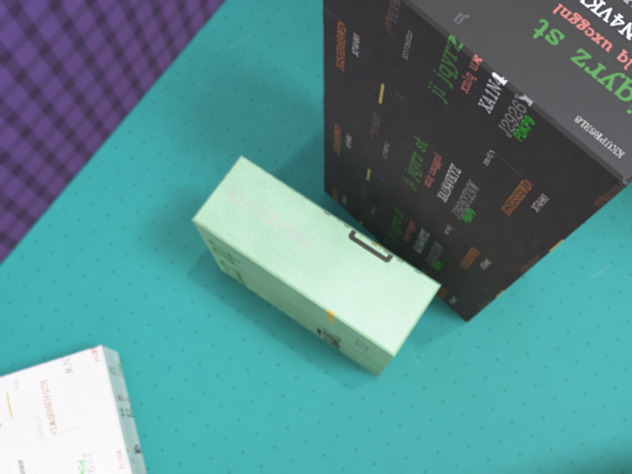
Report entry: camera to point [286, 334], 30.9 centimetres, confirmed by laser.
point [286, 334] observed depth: 30.9 centimetres
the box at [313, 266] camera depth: 24 centimetres
